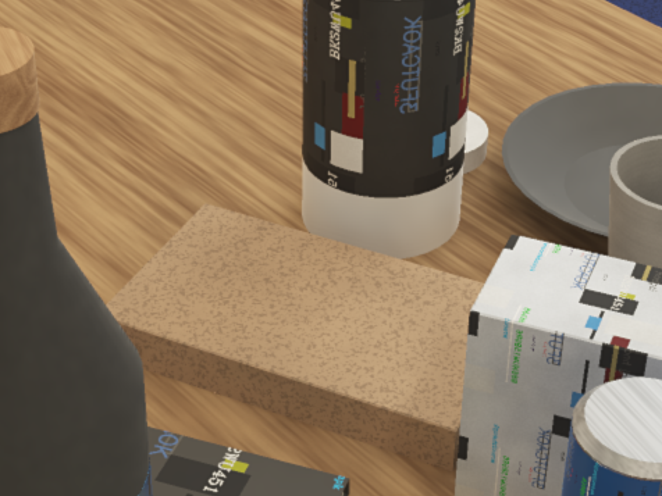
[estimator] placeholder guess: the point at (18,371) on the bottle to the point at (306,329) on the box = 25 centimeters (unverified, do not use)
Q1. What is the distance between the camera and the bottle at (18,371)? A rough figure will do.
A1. 47 centimeters

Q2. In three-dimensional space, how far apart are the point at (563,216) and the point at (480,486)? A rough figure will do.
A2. 22 centimeters

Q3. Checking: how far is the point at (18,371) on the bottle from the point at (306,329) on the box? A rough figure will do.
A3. 33 centimeters

